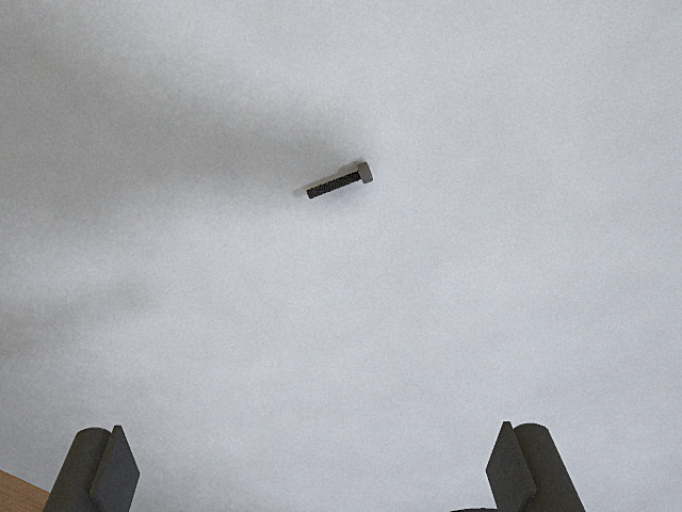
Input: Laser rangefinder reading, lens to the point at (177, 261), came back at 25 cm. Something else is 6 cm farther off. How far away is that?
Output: 31 cm
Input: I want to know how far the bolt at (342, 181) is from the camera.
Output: 21.9 cm
